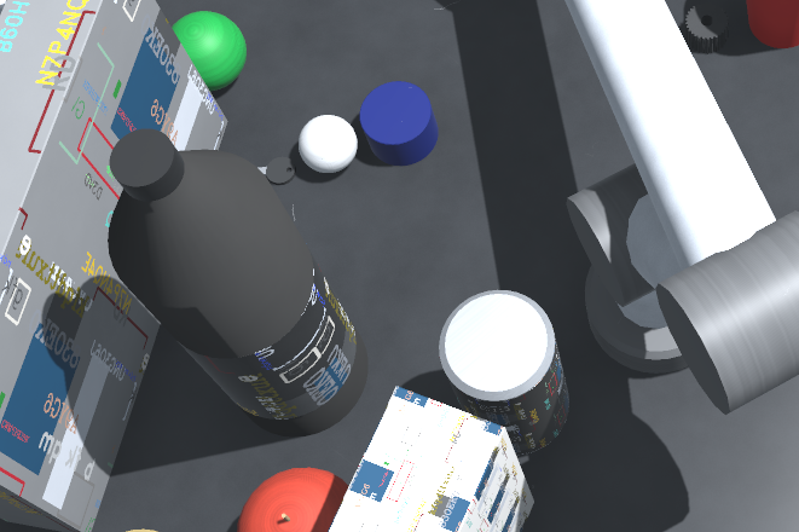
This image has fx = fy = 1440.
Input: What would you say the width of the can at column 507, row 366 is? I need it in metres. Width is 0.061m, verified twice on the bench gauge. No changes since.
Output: The can at column 507, row 366 measures 0.061m across.
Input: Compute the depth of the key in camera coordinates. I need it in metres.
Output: Measured from the camera, the key is 0.978m away.
